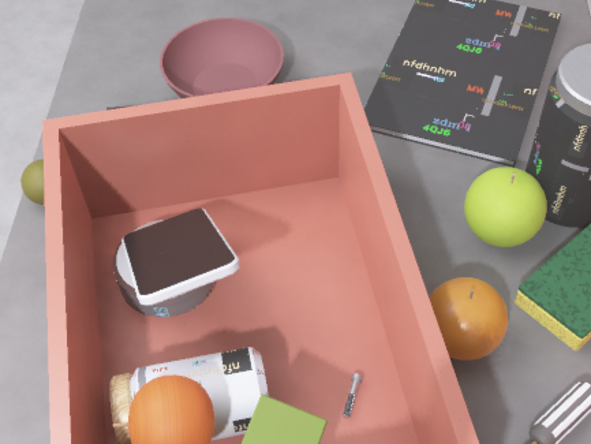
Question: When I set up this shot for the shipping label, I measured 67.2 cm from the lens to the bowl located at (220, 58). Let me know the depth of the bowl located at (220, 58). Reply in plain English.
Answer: 67.2 cm.

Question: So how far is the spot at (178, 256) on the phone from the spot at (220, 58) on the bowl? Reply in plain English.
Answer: Straight line: 25.4 cm.

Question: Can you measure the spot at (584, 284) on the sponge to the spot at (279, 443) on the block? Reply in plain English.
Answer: 22.5 cm

